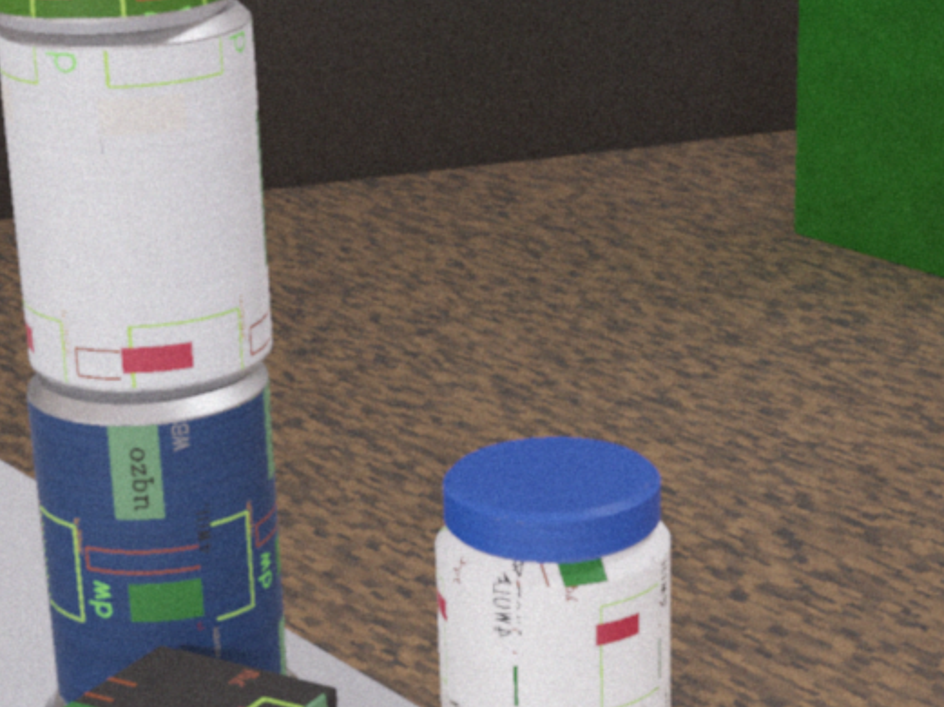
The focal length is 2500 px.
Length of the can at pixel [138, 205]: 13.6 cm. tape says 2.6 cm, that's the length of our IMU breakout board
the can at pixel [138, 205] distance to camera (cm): 91.2
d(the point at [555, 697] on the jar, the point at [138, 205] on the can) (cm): 23.7
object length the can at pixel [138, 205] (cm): 13.6
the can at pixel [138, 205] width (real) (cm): 9.2
